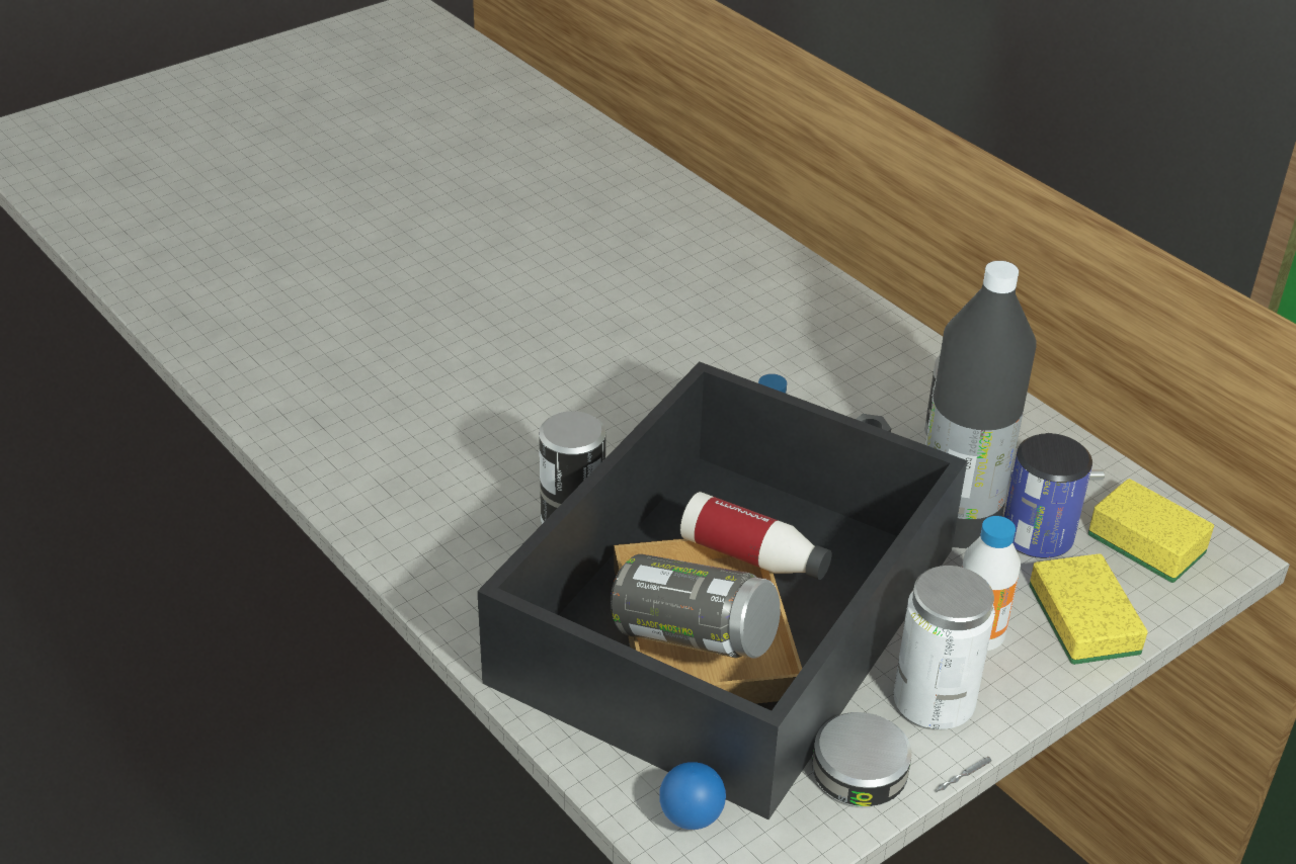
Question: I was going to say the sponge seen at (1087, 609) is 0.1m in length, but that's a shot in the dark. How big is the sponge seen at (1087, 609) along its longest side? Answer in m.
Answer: 0.11m

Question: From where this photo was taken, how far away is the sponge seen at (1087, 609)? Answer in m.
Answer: 1.67m

